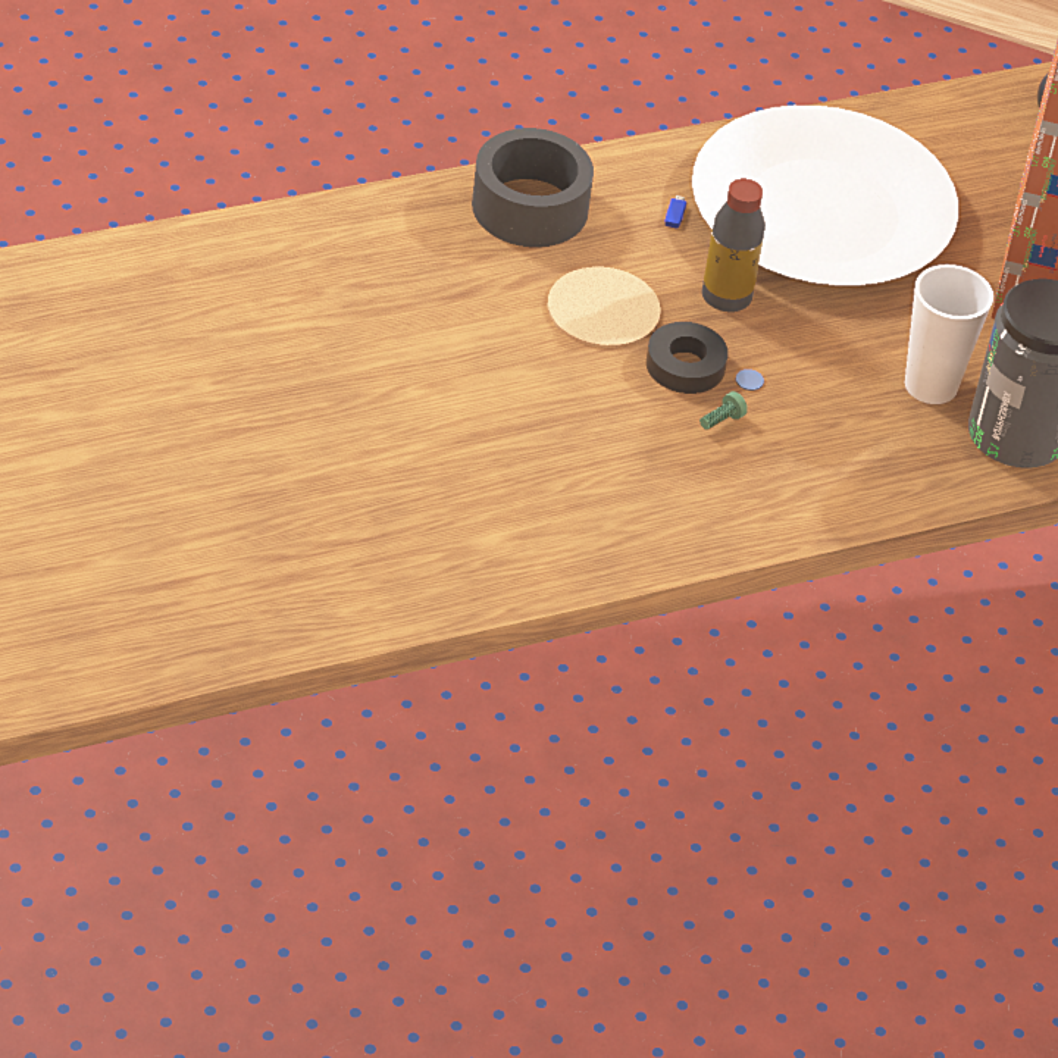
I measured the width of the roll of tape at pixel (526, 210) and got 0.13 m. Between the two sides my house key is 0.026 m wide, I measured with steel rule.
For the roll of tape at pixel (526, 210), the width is 0.13 m.
